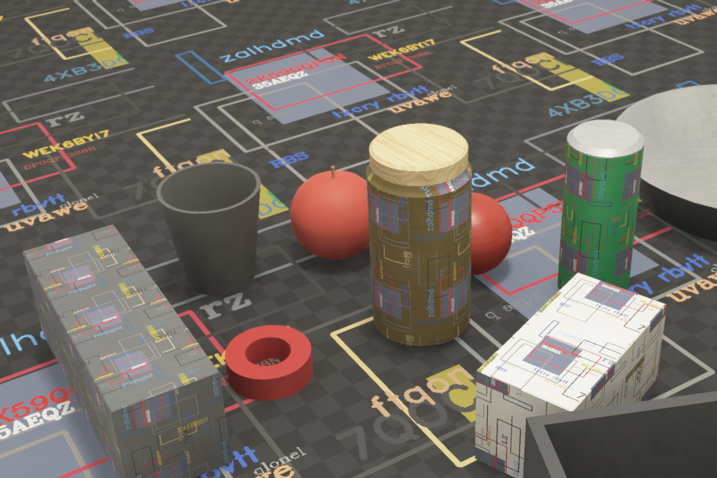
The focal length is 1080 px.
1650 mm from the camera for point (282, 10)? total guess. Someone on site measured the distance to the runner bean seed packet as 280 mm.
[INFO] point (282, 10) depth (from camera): 1365 mm
